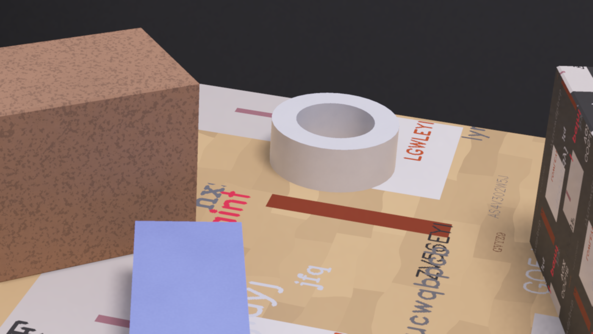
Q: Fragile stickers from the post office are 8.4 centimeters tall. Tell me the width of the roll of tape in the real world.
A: Approximately 5.1 centimeters
